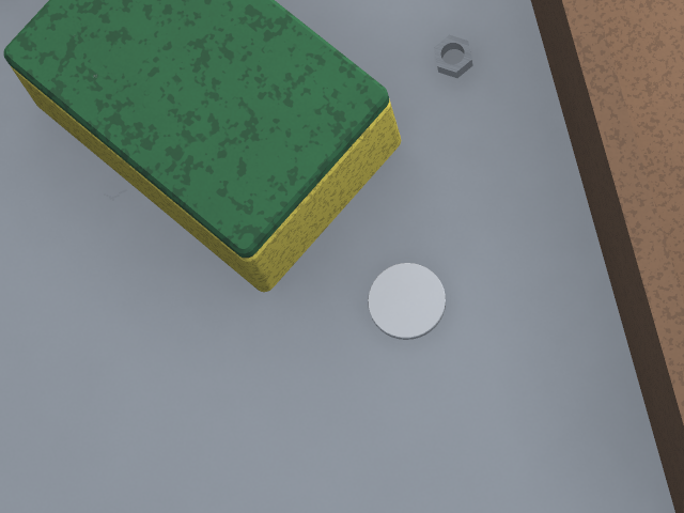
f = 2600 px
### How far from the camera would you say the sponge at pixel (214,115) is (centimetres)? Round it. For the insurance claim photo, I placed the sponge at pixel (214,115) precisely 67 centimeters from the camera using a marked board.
67

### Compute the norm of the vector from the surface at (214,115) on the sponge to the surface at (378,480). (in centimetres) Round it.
10

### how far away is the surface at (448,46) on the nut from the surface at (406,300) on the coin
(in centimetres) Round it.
7

